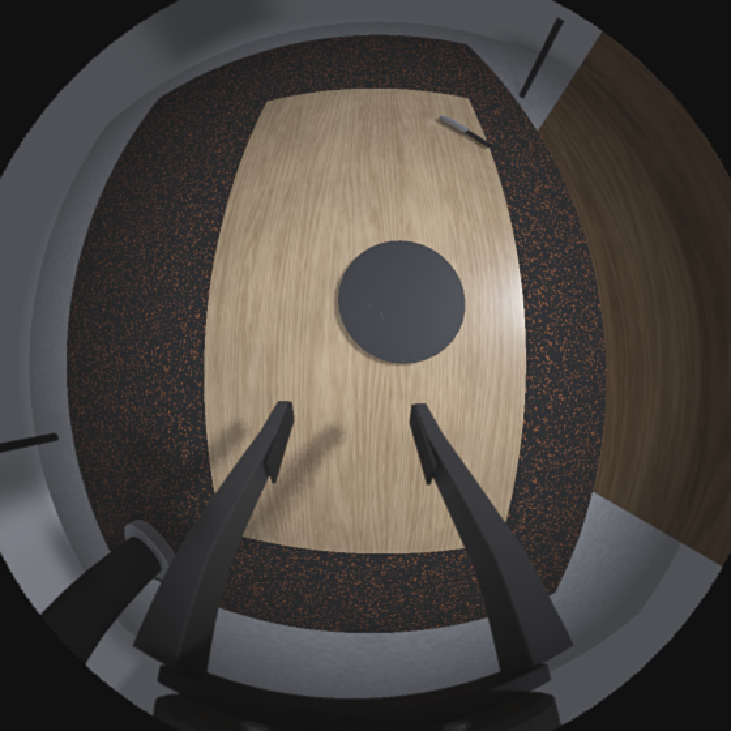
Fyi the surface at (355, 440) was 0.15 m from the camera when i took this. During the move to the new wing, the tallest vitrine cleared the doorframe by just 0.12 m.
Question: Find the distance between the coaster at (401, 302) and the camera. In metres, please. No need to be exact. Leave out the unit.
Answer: 0.15

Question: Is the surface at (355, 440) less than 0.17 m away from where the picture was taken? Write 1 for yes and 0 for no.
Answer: 1

